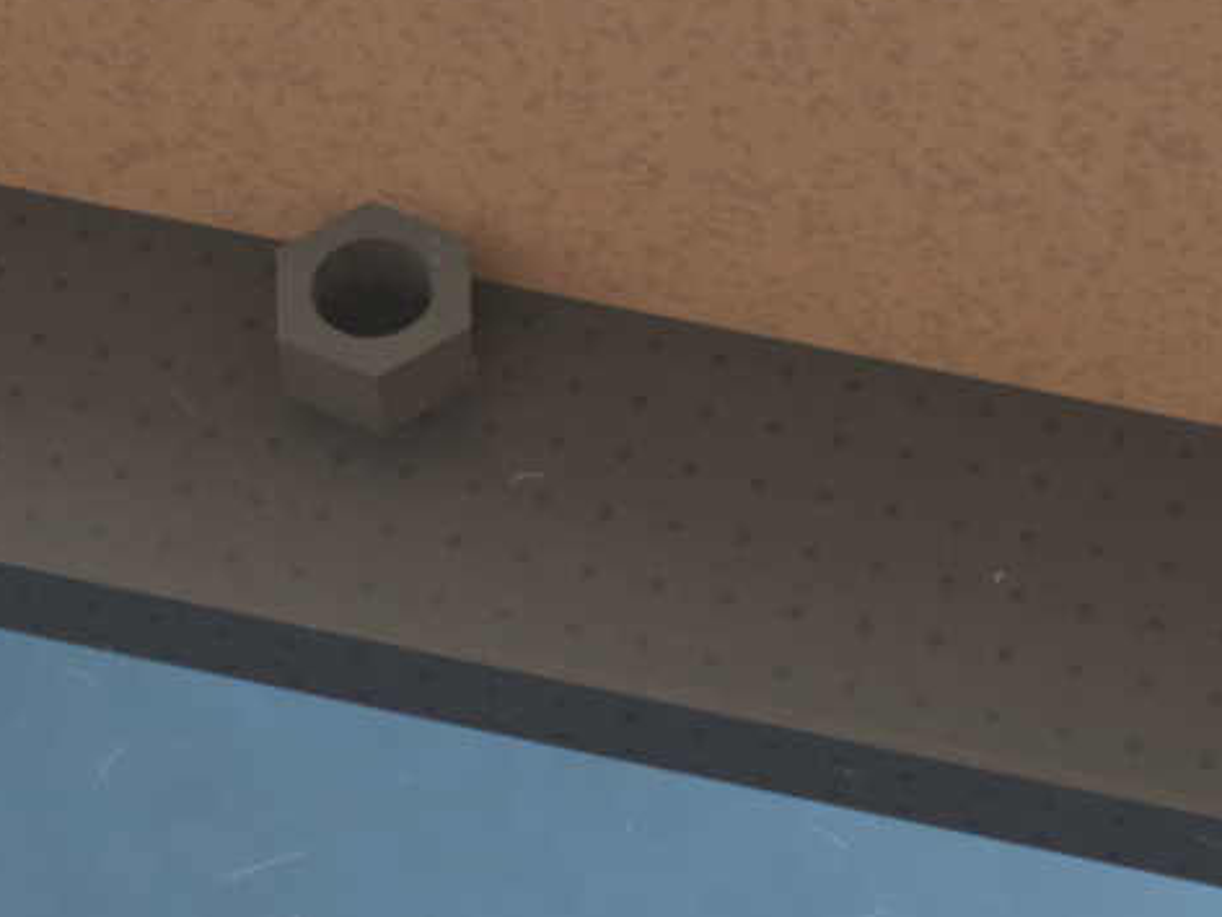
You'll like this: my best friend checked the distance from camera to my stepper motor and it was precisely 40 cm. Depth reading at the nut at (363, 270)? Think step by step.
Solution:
True size ≈ 3.2 cm
Edges: (277, 322), (471, 312)
Size in pixels = sqrt((471 - 277)^2 + (322 - 312)^2) = 194 px
Focal length ≈ 3240 px
Depth = focal length * true size / size in pixels = 3240 * 3.2 / 194 = 53.4 cm
